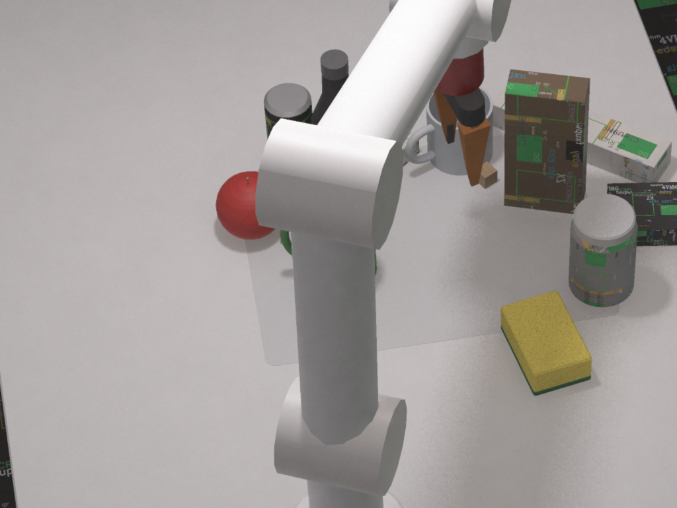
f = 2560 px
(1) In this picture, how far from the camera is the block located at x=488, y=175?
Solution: About 9.6 ft.
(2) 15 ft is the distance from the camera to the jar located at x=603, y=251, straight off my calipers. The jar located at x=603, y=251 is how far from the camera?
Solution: 15 ft.
